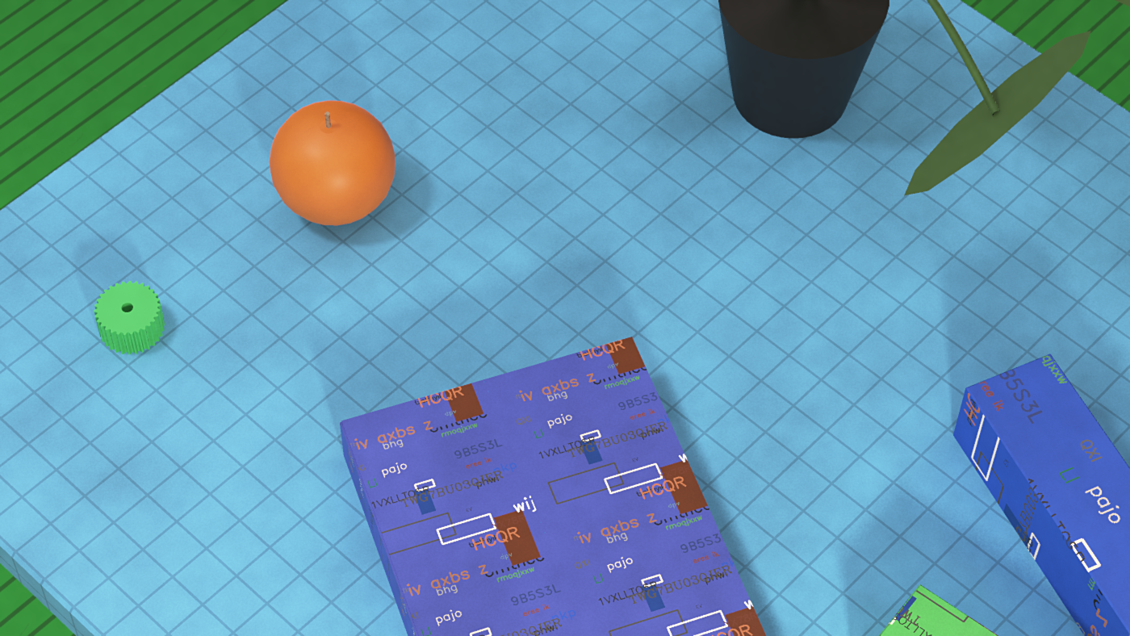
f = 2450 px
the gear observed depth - 4.1 ft
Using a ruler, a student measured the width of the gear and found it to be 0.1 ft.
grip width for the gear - 0.1 ft
